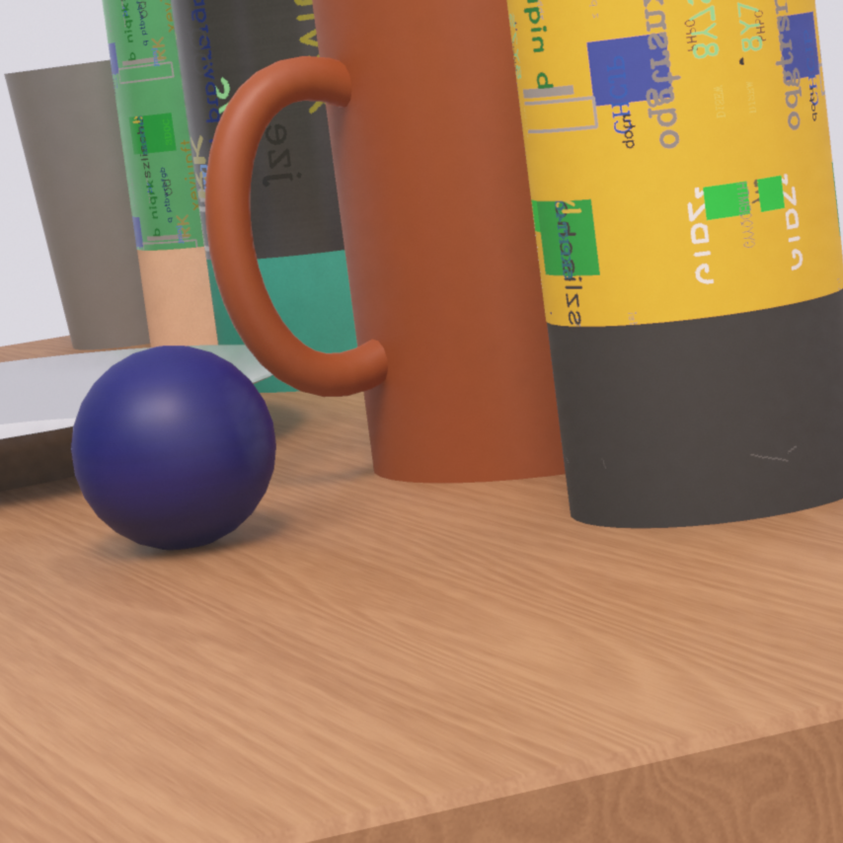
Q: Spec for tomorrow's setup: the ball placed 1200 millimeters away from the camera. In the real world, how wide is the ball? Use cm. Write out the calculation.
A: Depth: about 59.8 cm
Edge pixels: (101, 520), (245, 376)
Span in the image = sqrt((245 - 101)^2 + (520 - 376)^2) = 204 px
Focal length: about 2900 px
Real span = depth * span in the image / focal length = 59.8 * 204 / 2900 = 4.2 cm
